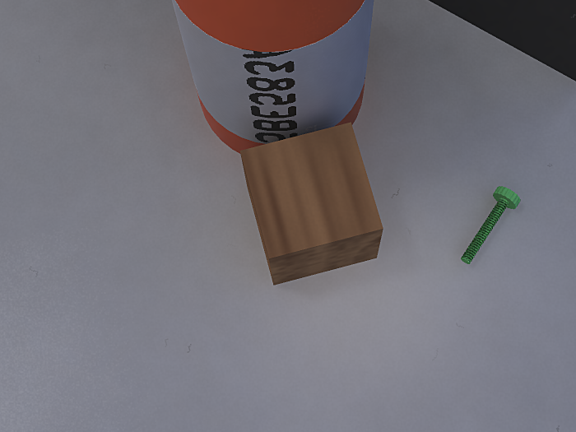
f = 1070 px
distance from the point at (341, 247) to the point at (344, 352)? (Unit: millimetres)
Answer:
31 mm
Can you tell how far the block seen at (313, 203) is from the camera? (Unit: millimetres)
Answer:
261 mm
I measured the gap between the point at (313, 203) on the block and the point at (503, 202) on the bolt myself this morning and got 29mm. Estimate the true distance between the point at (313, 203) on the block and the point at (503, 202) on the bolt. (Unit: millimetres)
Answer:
29 mm
